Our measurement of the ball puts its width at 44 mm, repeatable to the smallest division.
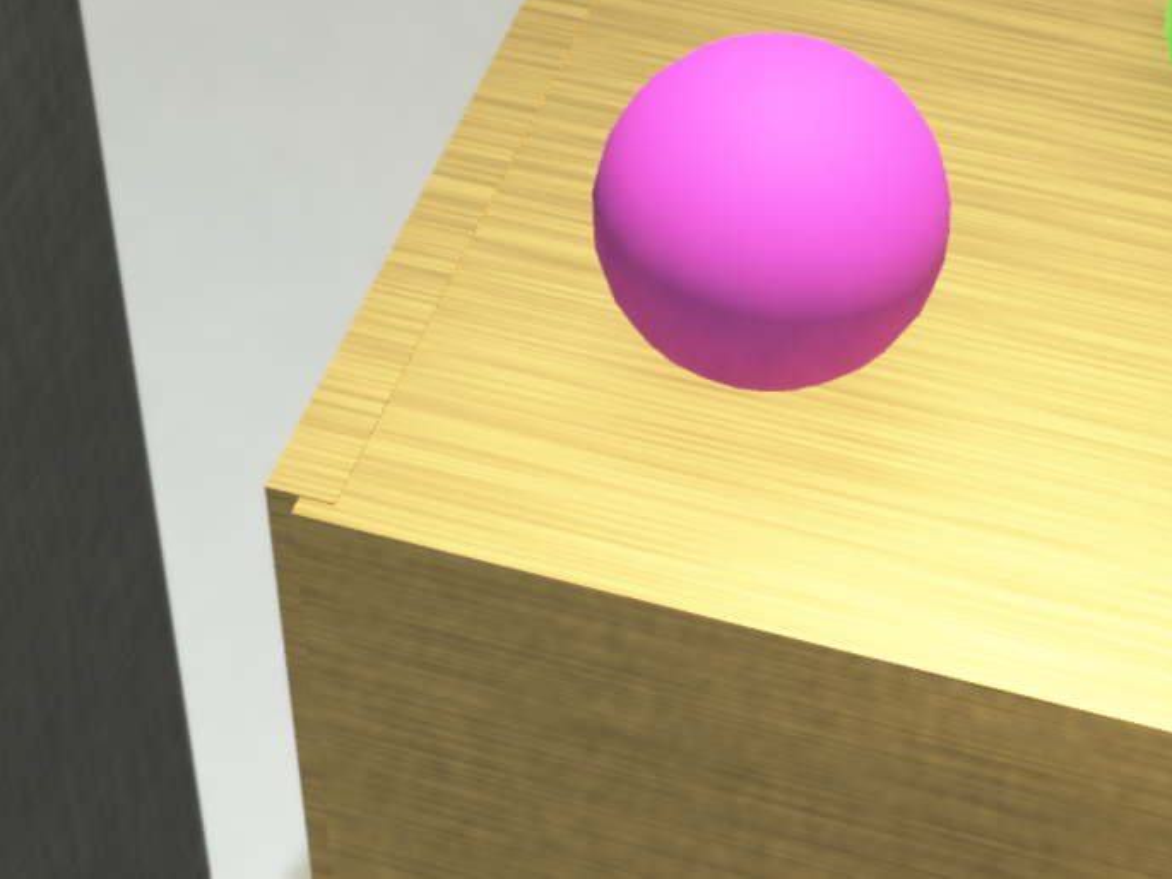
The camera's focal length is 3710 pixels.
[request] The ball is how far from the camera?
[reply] 446 mm
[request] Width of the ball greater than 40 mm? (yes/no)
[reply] Yes
